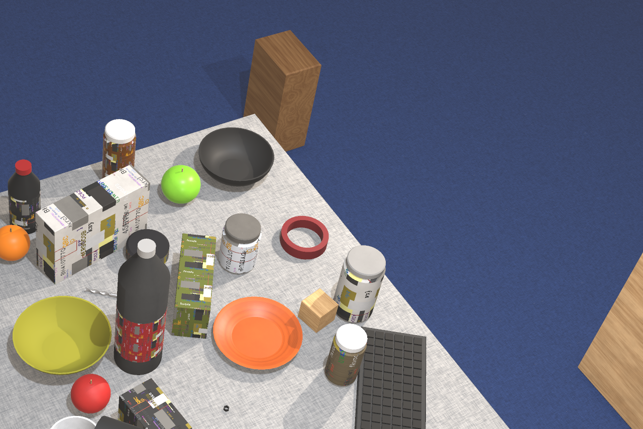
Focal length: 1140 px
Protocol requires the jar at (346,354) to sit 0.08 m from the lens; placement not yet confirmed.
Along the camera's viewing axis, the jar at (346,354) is 2.05 m out.
